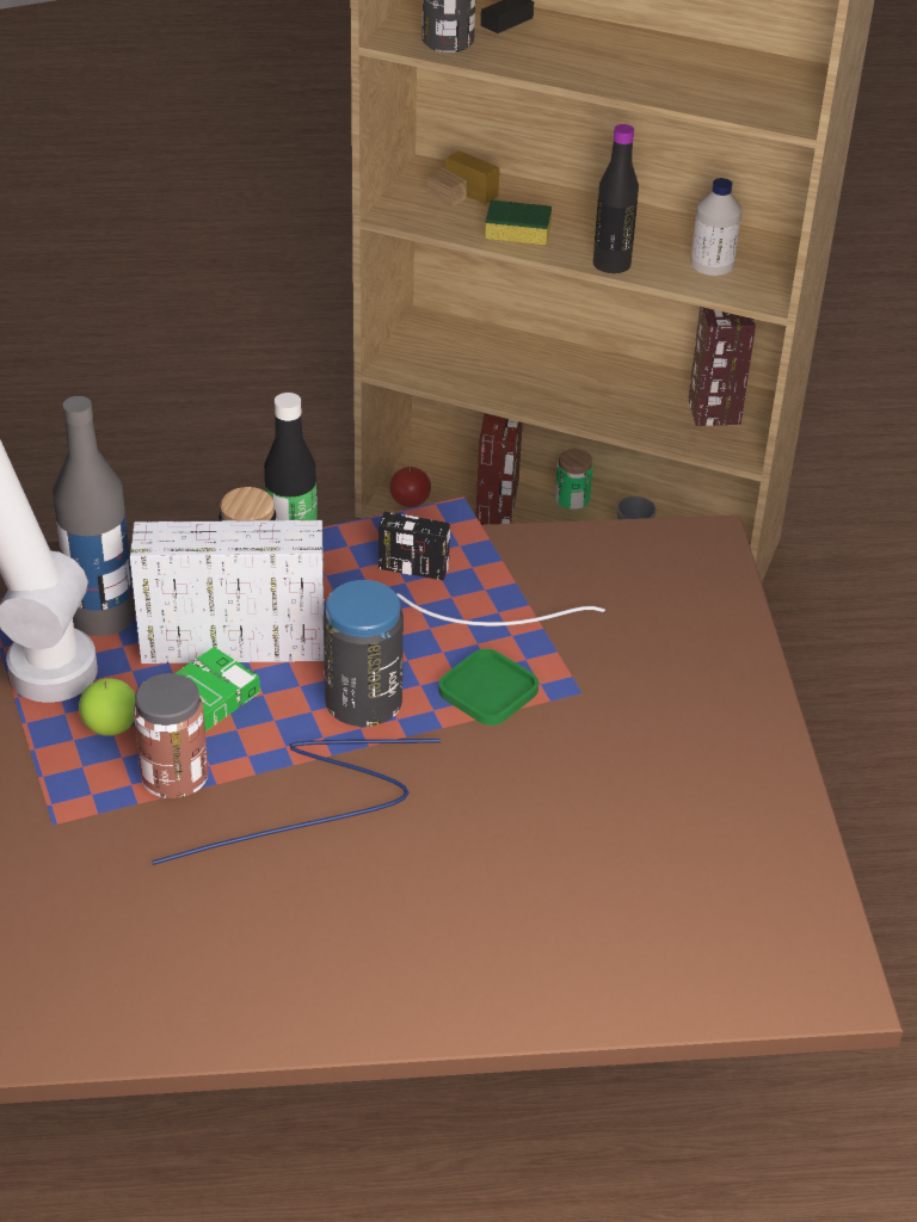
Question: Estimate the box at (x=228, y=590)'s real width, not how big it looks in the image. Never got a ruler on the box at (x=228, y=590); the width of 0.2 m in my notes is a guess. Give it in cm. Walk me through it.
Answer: Distance ≈ 220.6 cm
Edge pixels: (134, 592), (323, 590)
Span in pixels = √((323 − 134)² + (592 − 590)²) = 189 px
Focal length ≈ 2000 px
Real span = distance × span in pixels ÷ focal length = 220.6 × 189 ÷ 2000 = 20.8 cm
